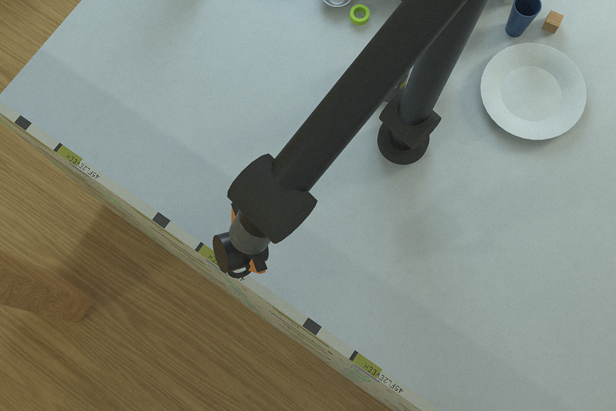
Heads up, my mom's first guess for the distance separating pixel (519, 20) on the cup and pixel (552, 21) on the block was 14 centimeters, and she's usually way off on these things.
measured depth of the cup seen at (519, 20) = 161.5 centimeters
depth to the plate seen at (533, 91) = 166.1 centimeters
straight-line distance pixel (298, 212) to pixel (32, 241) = 188.9 centimeters
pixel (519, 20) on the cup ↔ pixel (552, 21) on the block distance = 11.5 centimeters
